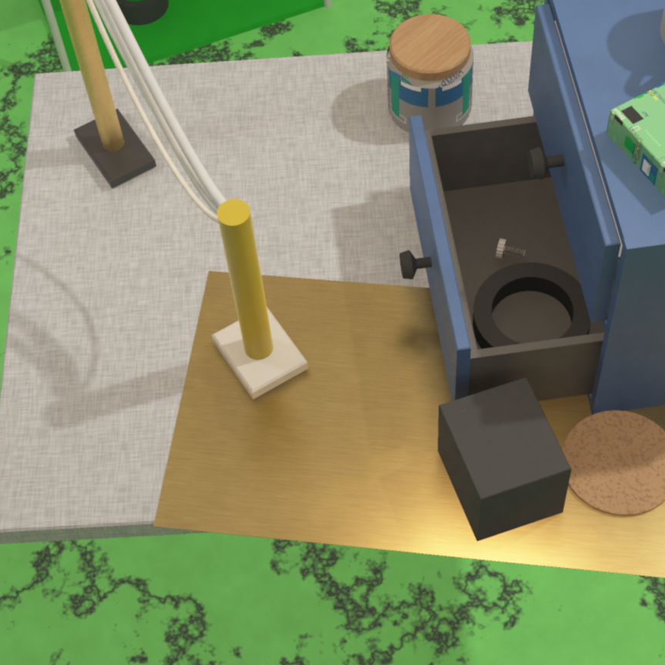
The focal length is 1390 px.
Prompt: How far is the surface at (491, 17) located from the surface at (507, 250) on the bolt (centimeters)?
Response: about 144.7 centimeters

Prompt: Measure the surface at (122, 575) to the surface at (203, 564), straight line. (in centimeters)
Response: about 12.4 centimeters

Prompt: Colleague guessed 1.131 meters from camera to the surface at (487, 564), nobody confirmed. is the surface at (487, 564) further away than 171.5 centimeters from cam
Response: yes

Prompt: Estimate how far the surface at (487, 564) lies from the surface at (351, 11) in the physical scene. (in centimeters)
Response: about 117.9 centimeters

